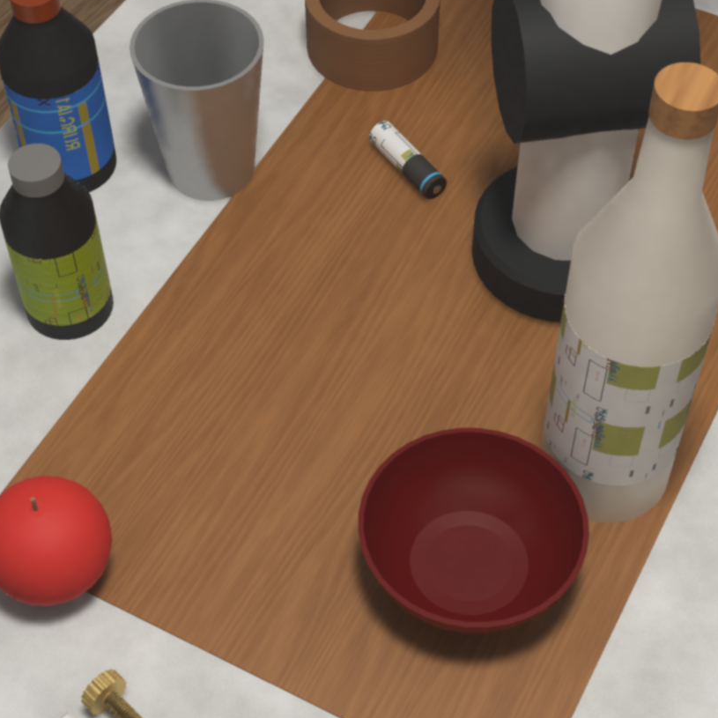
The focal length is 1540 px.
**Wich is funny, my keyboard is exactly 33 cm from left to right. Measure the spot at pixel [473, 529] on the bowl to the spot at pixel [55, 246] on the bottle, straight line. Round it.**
A string stretched from the spot at pixel [473, 529] on the bowl to the spot at pixel [55, 246] on the bottle would measure 29 cm.

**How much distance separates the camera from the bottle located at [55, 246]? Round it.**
The scene depth at the bottle located at [55, 246] is 89 cm.

